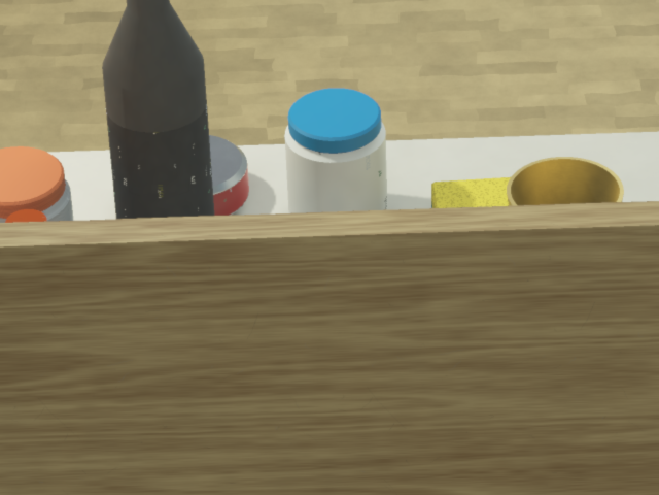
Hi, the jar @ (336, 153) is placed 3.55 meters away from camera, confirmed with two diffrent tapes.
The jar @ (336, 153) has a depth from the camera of 3.55 meters.
